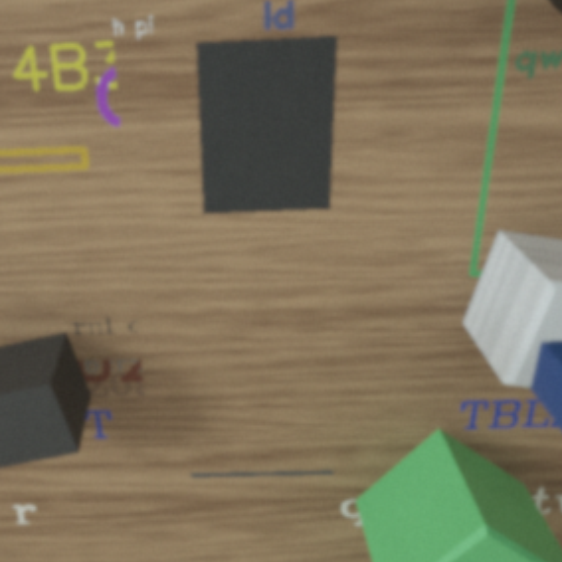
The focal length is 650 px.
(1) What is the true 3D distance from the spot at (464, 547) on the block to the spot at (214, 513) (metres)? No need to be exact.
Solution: 0.08m
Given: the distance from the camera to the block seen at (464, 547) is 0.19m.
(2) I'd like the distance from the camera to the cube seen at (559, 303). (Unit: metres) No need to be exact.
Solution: 0.16m
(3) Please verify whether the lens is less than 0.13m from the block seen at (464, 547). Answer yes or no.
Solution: No
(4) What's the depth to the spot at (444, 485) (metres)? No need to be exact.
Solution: 0.2m
